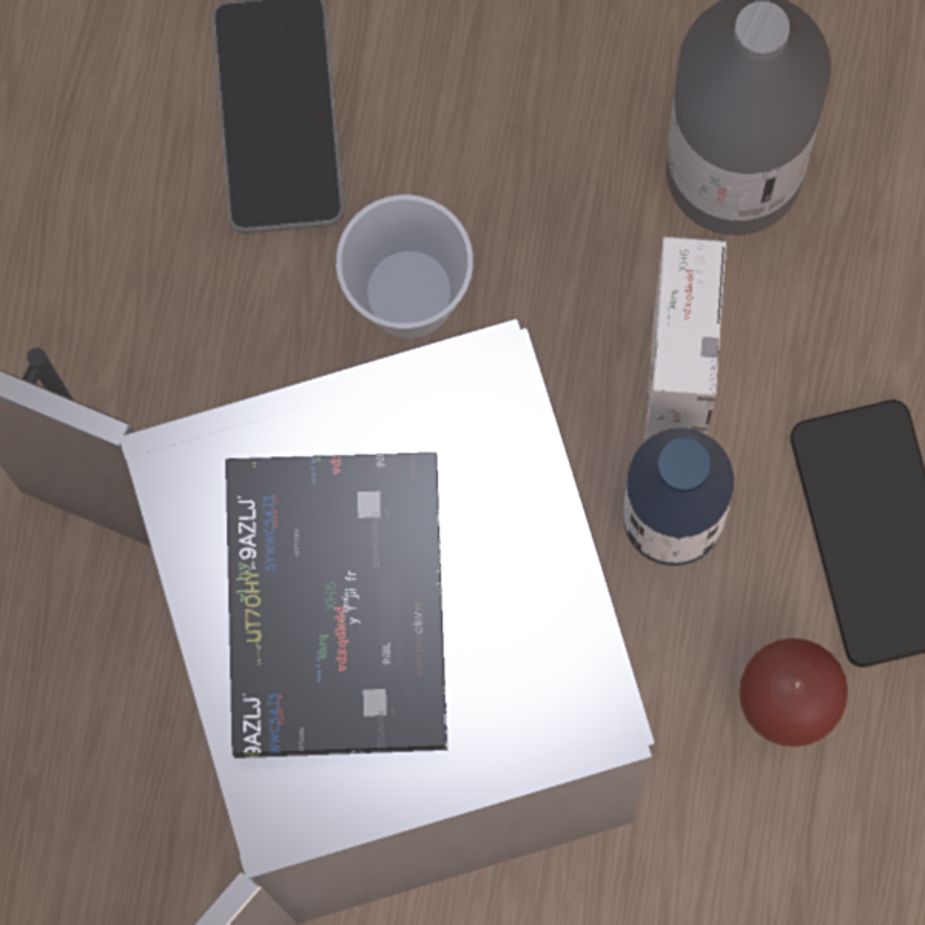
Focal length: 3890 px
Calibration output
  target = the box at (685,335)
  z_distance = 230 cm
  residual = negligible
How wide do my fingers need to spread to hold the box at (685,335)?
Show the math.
Distance from the camera = 230.0 cm (from the question)
Opposite edges: (652, 338), (719, 343)
Size in pixels = sqrt((719 - 652)^2 + (343 - 338)^2) = 67 px
Actual size = distance from the camera * size in pixels / focal length = 230.0 * 67 / 3890 = 4.0 cm
